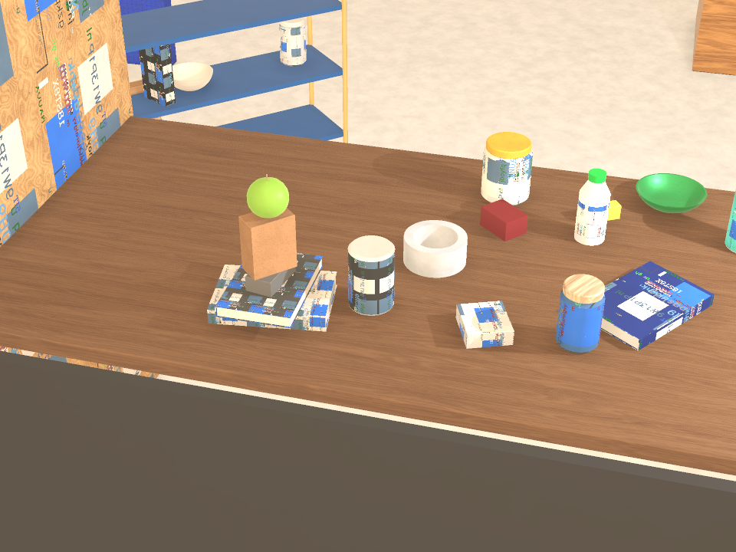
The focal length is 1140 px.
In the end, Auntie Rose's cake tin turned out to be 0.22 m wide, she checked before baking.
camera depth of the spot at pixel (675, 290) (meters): 1.84
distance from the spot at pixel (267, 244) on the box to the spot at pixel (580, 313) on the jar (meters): 0.48
